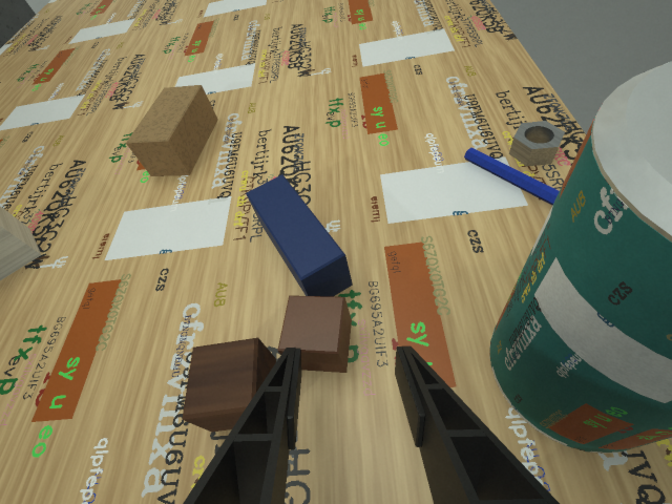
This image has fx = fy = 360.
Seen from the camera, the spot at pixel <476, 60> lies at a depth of 307 millimetres.
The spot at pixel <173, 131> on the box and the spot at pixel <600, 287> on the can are 264 millimetres apart.
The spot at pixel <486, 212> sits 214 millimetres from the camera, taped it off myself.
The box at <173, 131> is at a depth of 257 millimetres.
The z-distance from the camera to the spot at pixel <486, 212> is 214 millimetres.
